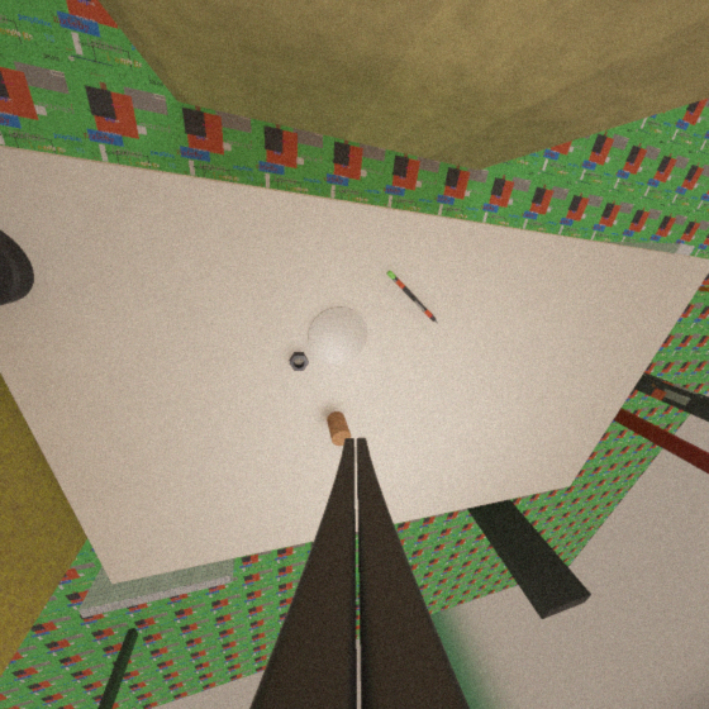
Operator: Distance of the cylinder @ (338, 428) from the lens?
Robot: 416 mm
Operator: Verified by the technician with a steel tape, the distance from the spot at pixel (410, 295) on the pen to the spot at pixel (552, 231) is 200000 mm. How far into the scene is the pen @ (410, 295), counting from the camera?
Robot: 389 mm
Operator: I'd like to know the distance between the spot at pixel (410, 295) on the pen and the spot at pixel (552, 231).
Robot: Roughly 1632 mm. The 200000 mm figure must have the wrong number or unit.
